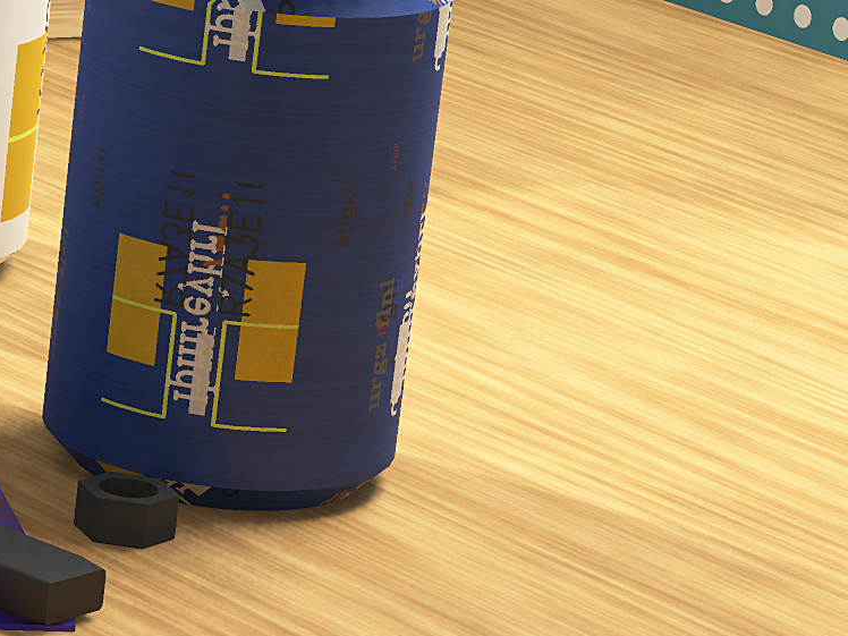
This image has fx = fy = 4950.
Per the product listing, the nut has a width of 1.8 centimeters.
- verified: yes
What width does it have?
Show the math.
Physical size ≈ 1.8 cm (your figure)
So the width is 1.8 cm.
